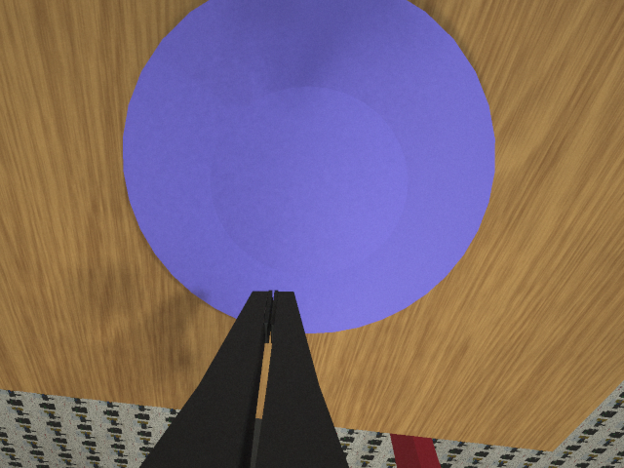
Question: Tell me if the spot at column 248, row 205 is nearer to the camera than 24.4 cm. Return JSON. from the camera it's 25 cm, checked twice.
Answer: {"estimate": false}

